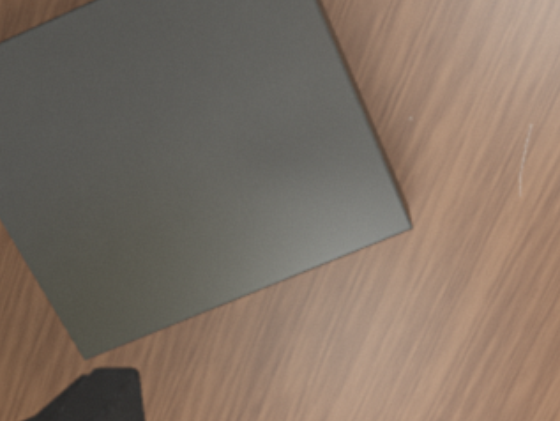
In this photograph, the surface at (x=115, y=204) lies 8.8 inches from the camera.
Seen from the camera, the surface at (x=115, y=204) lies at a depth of 8.8 inches.
